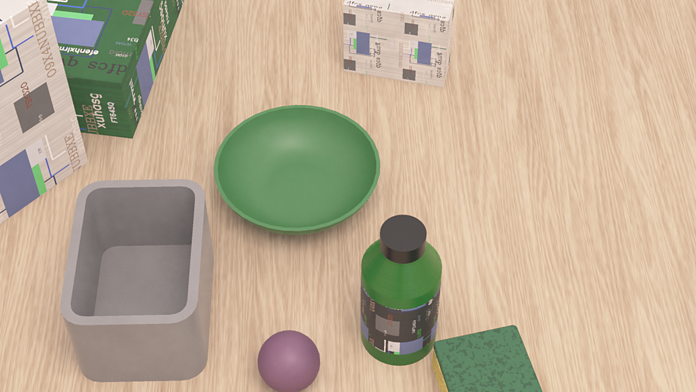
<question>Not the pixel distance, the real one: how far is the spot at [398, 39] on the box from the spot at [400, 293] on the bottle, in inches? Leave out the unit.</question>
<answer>11</answer>
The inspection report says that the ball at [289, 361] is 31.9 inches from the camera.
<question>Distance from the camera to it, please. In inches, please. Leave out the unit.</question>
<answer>31.9</answer>
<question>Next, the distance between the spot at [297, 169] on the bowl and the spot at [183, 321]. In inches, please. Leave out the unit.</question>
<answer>8.2</answer>
